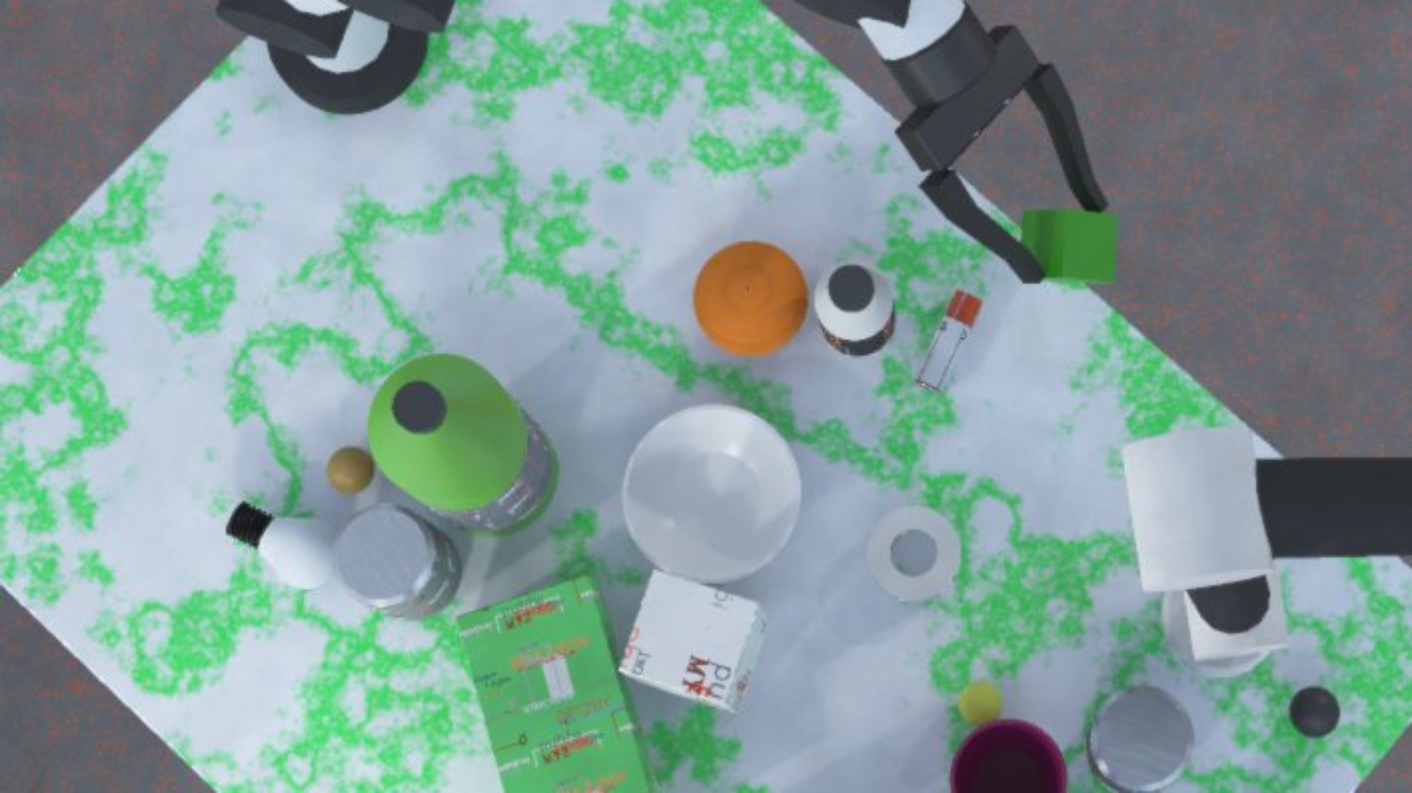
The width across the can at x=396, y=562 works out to 6 cm.
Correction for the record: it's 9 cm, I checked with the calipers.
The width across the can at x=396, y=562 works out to 9 cm.
